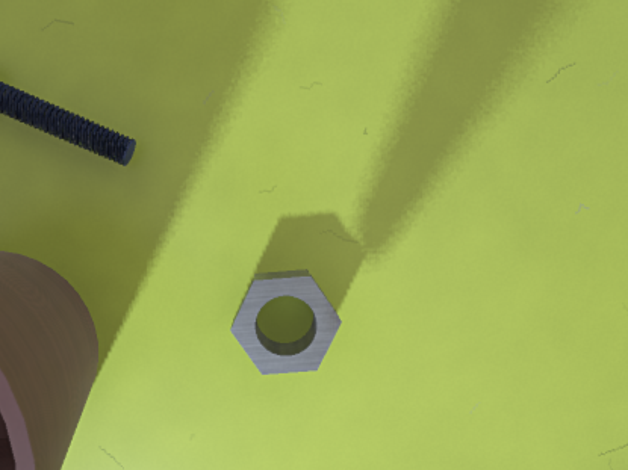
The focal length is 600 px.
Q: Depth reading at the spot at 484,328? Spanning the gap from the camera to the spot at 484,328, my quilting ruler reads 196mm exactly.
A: 196mm.
